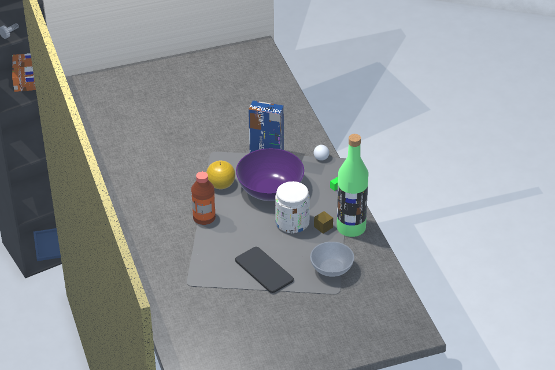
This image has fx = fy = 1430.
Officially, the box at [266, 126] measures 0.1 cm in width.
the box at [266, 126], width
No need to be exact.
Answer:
0.1 cm can't be right. It looks like about 0.1 m.
